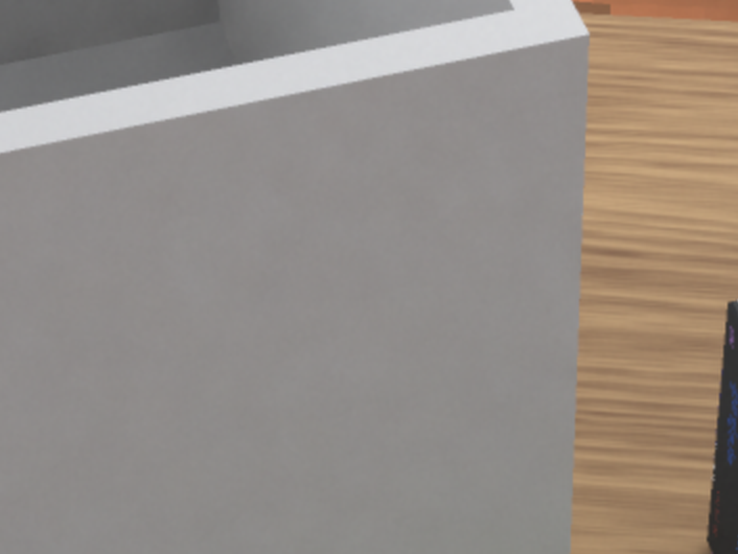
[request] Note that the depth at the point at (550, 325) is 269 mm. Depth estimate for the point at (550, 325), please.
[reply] That's given as 269 mm.
